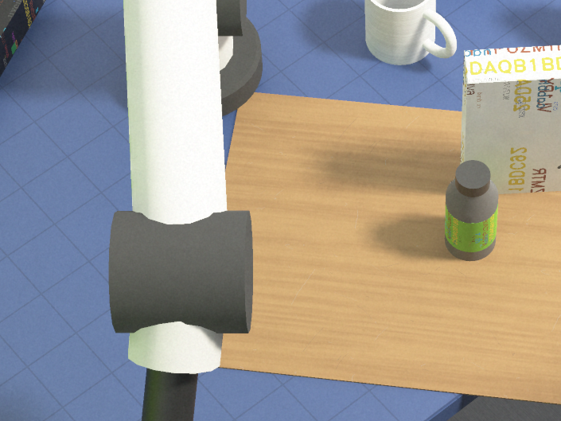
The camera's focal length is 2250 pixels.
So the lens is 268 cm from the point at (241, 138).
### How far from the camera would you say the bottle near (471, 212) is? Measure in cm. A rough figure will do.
249

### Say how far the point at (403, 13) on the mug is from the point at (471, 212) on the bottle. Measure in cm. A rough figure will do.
29

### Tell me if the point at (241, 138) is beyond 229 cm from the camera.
yes

